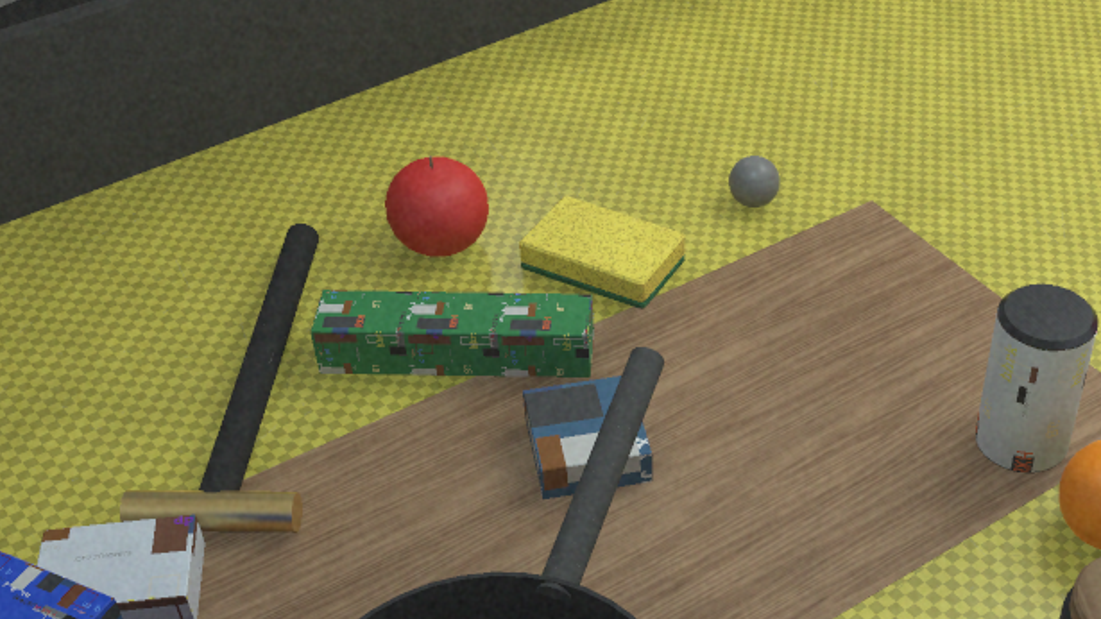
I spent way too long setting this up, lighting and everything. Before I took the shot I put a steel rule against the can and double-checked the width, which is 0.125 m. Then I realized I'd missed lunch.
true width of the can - 0.125 m
